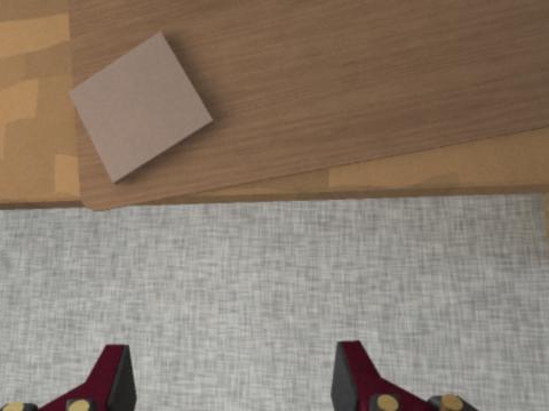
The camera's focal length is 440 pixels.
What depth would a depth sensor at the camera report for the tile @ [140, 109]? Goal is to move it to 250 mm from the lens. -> About 257 mm.
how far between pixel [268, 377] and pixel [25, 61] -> About 931 mm.
